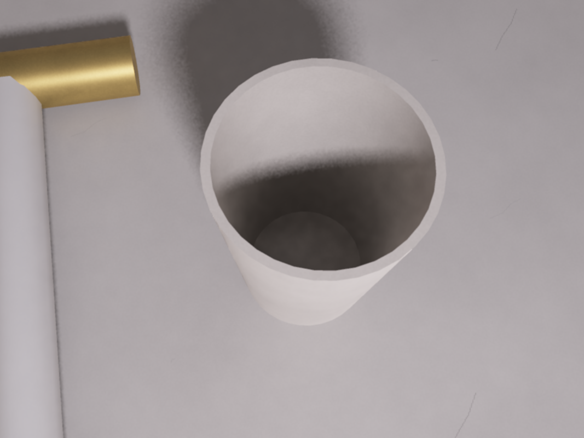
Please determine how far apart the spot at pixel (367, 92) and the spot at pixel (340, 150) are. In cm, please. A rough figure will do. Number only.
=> 4
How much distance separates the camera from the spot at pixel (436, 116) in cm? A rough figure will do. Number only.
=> 35
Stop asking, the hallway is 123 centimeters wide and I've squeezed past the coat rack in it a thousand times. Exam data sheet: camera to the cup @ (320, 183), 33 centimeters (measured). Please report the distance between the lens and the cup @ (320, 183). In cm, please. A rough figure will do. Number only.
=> 33
